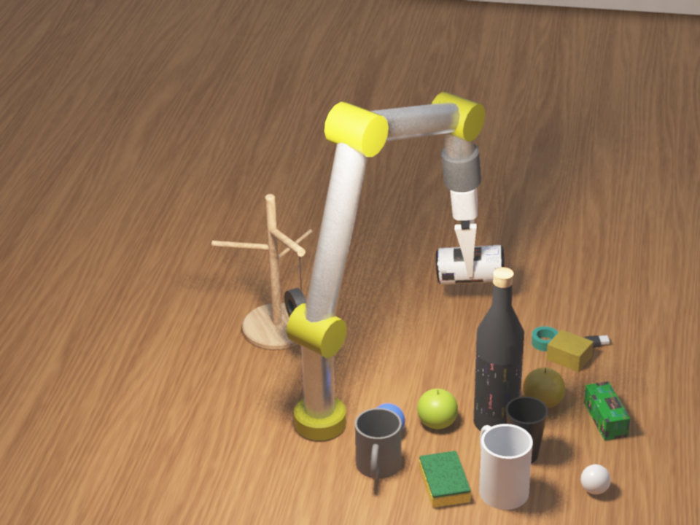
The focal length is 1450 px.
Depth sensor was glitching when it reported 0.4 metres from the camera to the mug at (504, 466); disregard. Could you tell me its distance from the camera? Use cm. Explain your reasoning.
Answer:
Actual span ≈ 13.0 cm
Edge pixels: (505, 509), (506, 424)
Span in the image = sqrt((506 - 505)^2 + (509 - 424)^2) = 85 px
Distance = focal length * actual span / span in the image = 1450 * 13.0 / 85 = 221.8 cm
